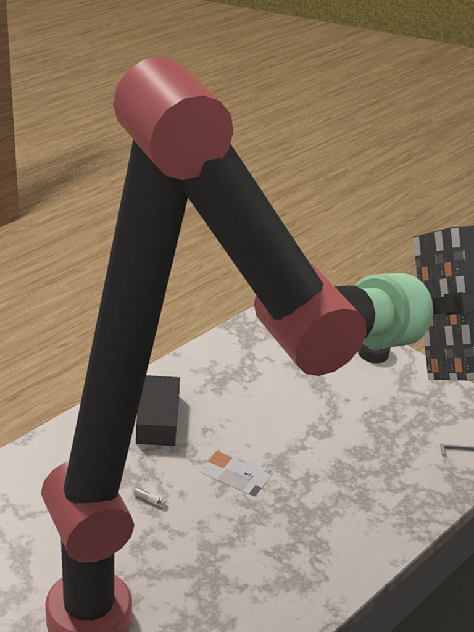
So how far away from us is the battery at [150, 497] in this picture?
138 centimeters from the camera.
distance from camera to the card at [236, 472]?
It's about 143.9 centimeters away.
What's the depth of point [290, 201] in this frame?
I'd say 347.7 centimeters.
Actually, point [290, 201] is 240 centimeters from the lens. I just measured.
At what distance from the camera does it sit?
240 centimeters.
